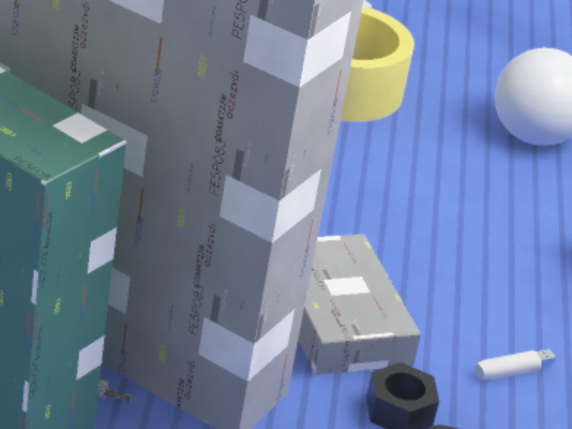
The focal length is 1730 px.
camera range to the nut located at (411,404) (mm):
1028
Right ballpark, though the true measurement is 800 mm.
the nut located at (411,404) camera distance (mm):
800
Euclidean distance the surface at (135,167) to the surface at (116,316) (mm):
84
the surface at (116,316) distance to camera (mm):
794
